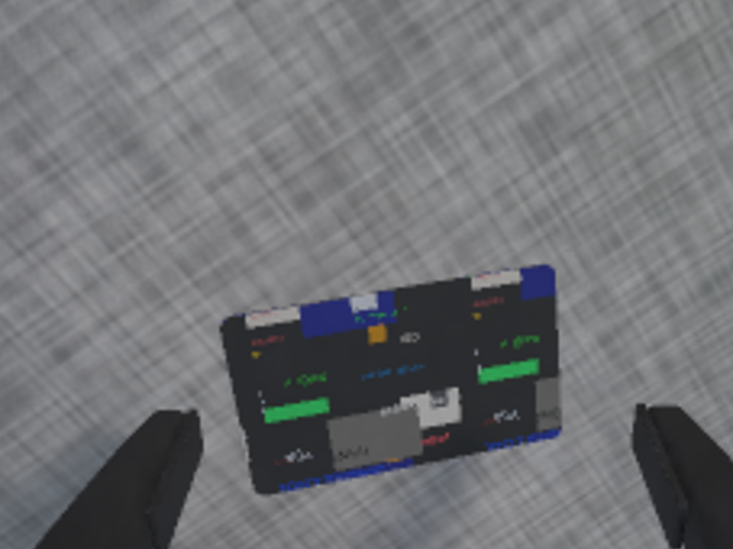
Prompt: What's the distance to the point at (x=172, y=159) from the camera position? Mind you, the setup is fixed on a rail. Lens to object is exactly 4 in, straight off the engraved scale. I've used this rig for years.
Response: 4 in.

